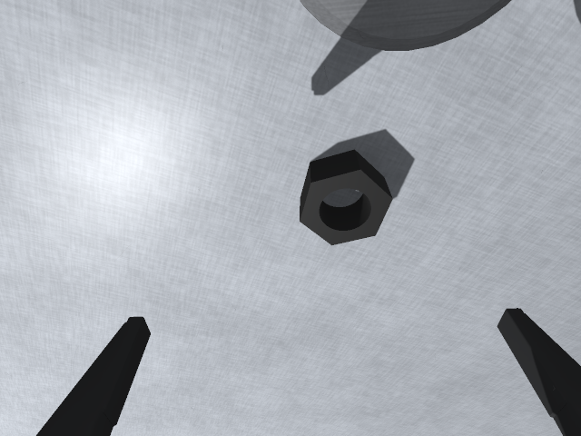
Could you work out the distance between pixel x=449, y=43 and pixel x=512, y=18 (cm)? 2.3 centimetres
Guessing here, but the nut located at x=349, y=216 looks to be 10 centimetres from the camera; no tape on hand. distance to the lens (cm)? 17.5 centimetres
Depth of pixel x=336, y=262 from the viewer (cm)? 20.8 centimetres
